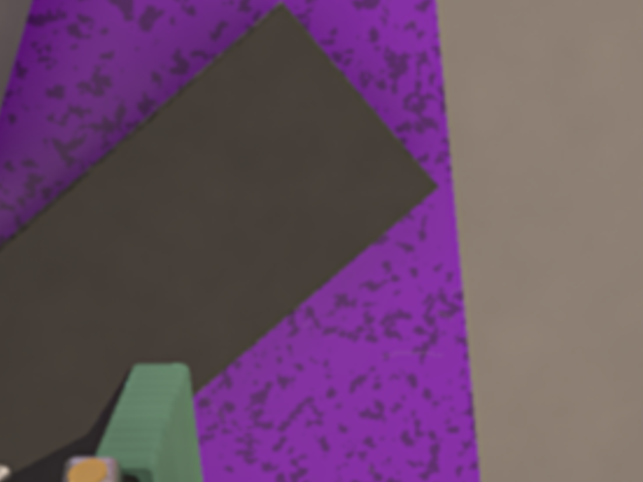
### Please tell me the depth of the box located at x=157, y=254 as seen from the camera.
approx. 287mm

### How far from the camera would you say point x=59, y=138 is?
approx. 299mm

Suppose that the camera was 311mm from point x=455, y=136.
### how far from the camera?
311mm

